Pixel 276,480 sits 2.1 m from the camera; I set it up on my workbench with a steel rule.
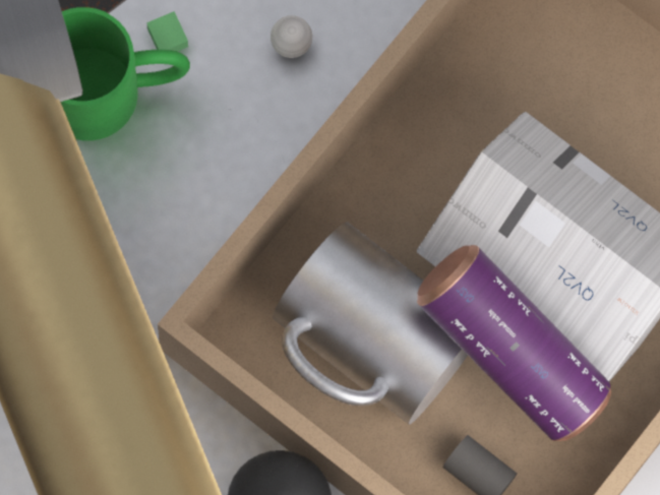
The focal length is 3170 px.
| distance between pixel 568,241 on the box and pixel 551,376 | 0.09 m. |
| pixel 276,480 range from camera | 2.1 m. |
